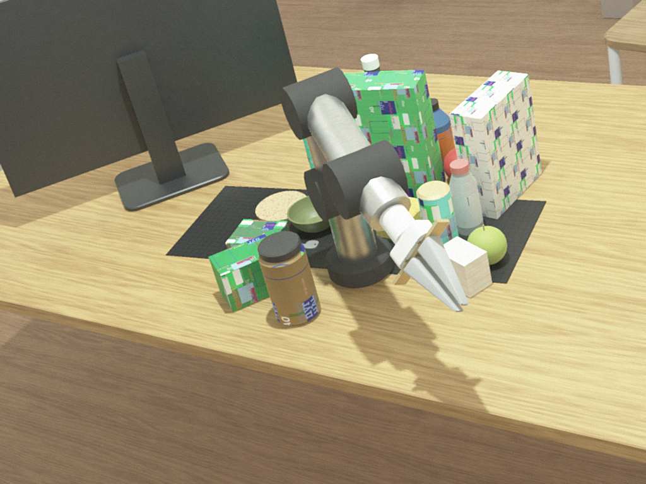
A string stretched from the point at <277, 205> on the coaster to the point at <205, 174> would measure 0.22 m.
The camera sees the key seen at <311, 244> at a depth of 1.97 m.
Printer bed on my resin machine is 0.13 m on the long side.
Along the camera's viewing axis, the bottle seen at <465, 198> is 1.85 m out.
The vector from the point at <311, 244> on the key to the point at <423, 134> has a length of 0.27 m.
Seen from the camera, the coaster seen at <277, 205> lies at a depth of 2.1 m.
